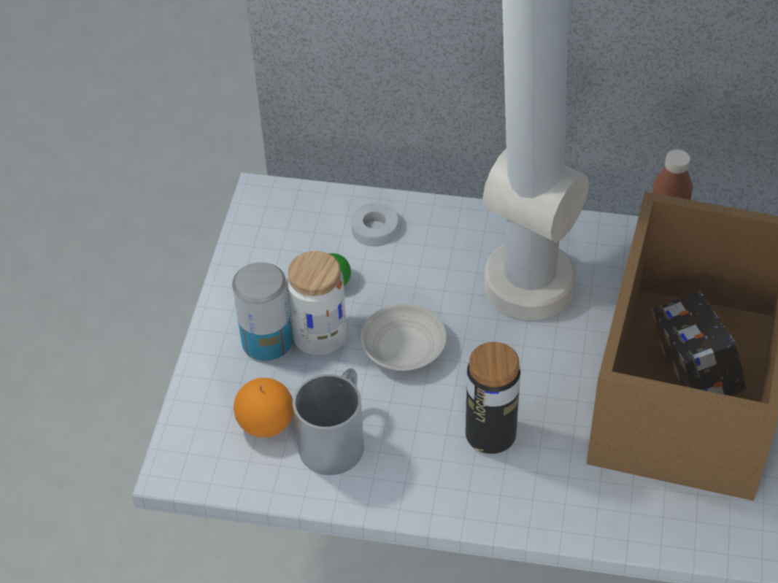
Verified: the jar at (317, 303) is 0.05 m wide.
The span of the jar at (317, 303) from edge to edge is 0.05 m.
